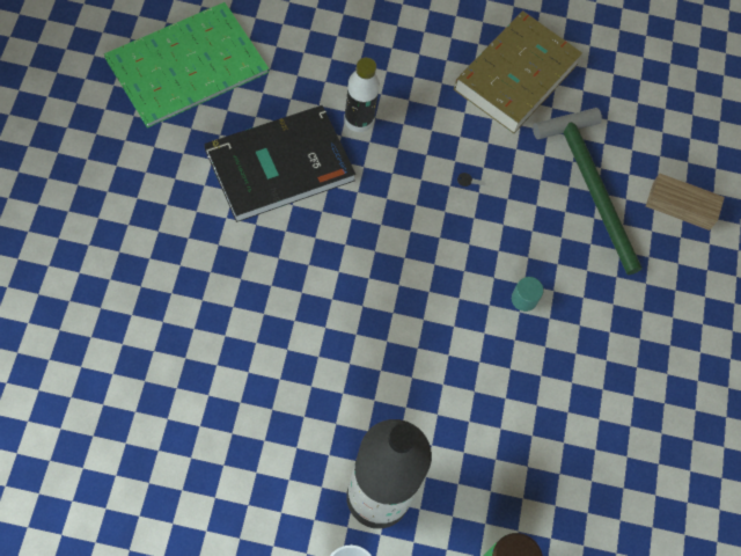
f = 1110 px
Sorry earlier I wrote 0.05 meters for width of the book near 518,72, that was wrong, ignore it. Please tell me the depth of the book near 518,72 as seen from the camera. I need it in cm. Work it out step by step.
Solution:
Actual size ≈ 13.1 cm
Edge pixels: (490, 45), (547, 98)
Apparent size = √((547 − 490)² + (98 − 45)²) = 78 px
Distance from the camera = focal length × actual size / apparent size = 1110 × 13.1 / 78 = 186.4 cm
